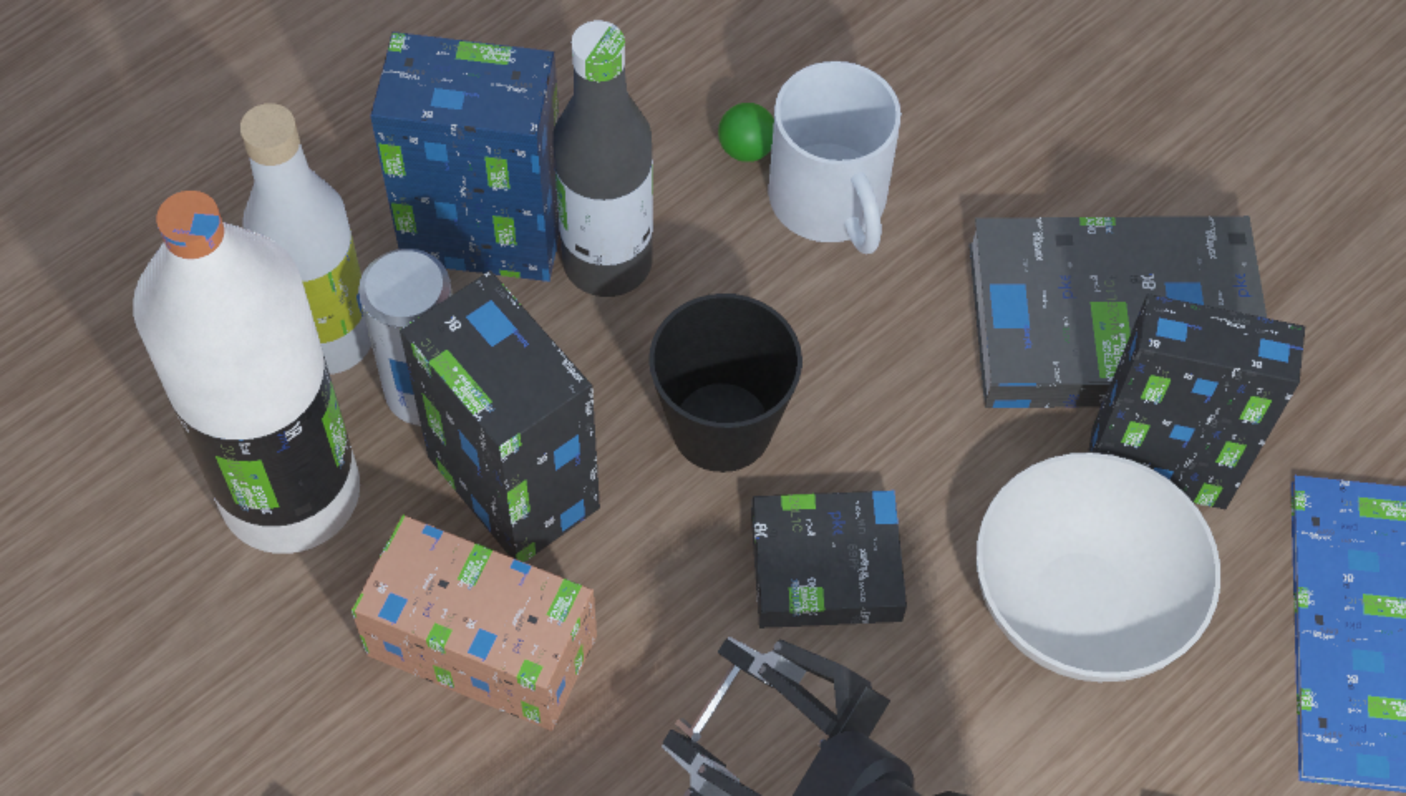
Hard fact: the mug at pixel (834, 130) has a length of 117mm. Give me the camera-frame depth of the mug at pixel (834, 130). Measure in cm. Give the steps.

Real size ~ 11.7 cm (your figure)
Edges: (816, 240), (846, 63)
Size in pixels = sqrt((846 - 816)**2 + (240 - 63)**2) = 180 px
Focal length ~ 2050 px
Depth = focal length * real size / size in pixels = 2050 * 11.7 / 180 = 133.2 cm
